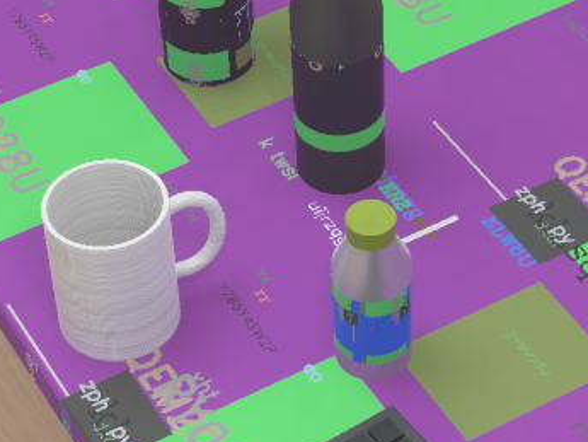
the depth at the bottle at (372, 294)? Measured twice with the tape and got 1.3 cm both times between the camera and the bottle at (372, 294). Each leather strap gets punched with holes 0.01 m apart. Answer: 1.3 cm can't be right. It looks like about 1.34 m.
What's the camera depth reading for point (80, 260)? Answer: 1.36 m.
